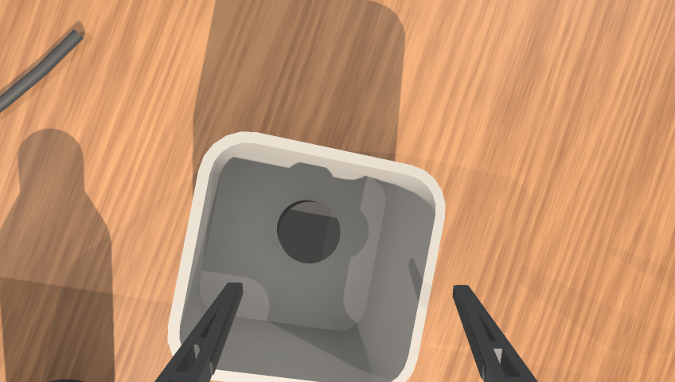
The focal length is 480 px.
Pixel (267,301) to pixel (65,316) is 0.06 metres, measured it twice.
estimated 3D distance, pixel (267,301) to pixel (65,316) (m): 0.06
